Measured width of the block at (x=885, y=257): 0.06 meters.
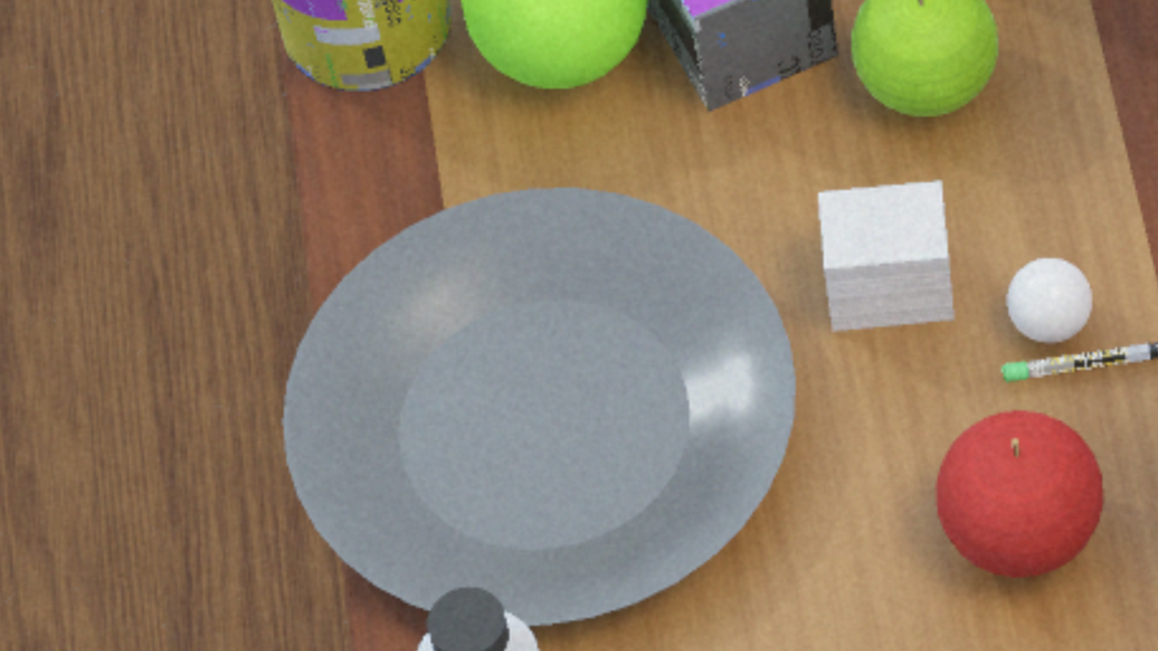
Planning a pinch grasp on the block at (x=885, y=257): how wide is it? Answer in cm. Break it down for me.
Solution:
Physical size: about 6.0 cm, as given
Answer: 6.0 cm
